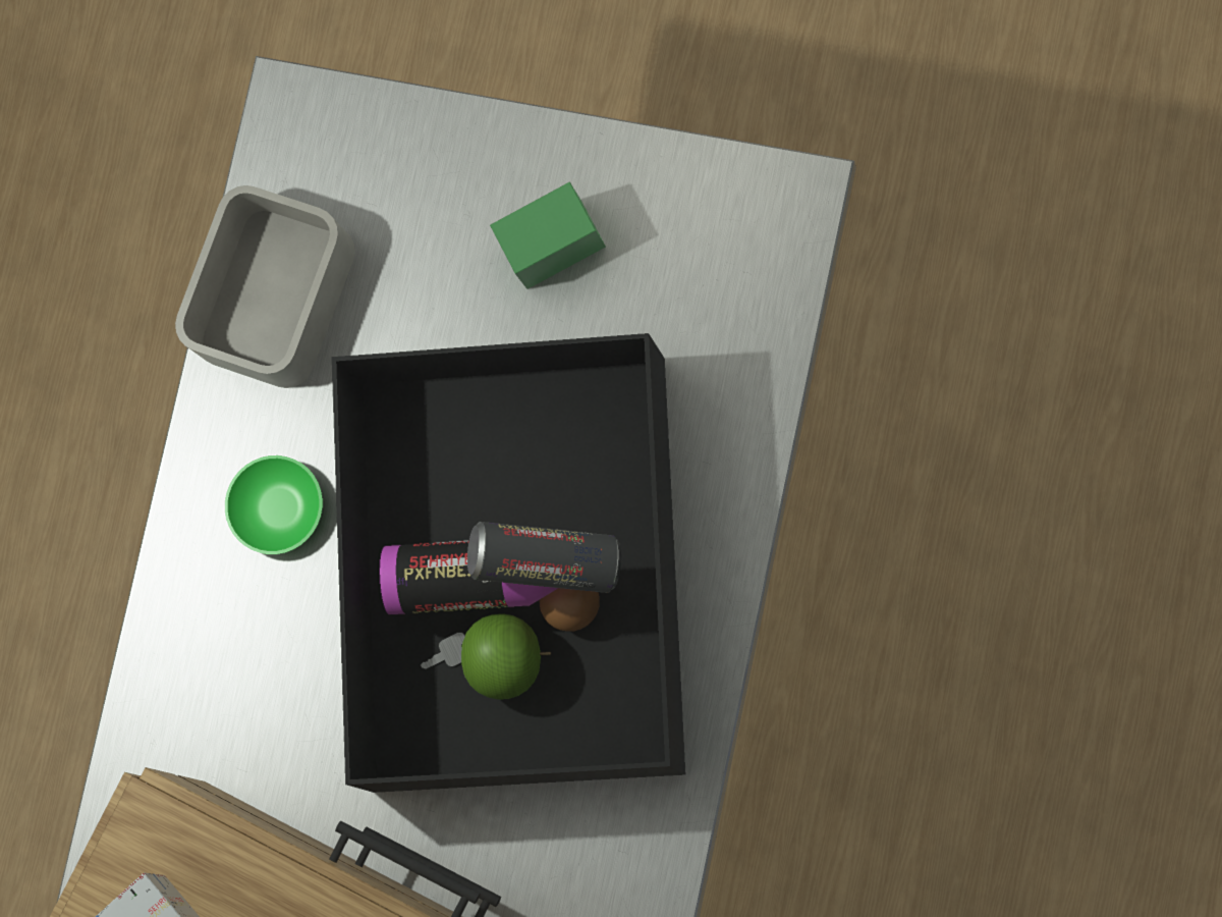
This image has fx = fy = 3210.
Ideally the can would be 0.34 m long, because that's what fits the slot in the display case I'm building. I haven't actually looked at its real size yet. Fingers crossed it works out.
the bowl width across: 0.09 m
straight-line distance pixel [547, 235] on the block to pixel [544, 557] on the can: 0.33 m
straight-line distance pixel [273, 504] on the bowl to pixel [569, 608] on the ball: 0.32 m
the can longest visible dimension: 0.14 m
